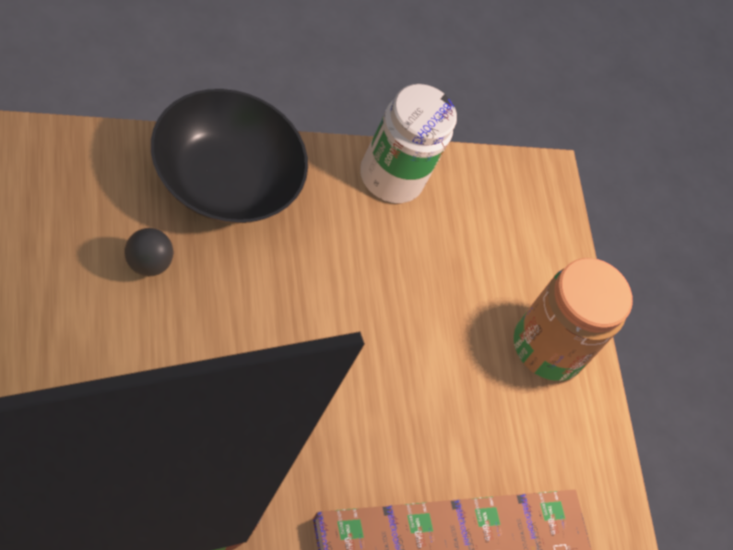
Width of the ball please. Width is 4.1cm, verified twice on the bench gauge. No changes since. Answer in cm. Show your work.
Physical span = 4.1 cm, as given
So the width is 4.1 cm.
